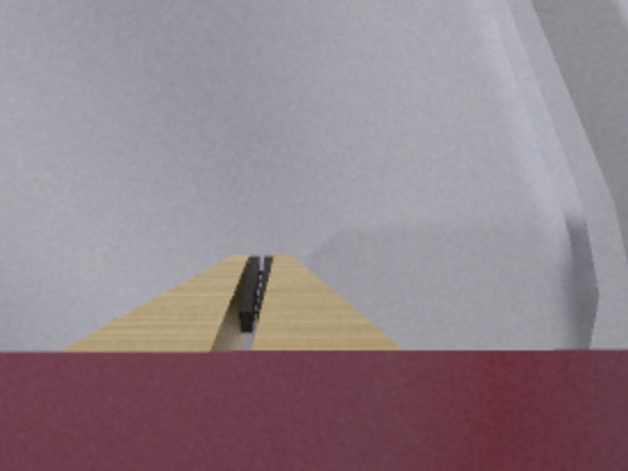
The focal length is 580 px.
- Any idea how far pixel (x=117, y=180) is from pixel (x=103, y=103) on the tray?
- 2.8 cm
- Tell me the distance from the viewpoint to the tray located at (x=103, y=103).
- 15.5 cm
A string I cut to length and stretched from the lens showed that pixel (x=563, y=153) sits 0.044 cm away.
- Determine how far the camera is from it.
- I think there's been a mix-up: it looks like 11.2 cm, not 0.044 cm.
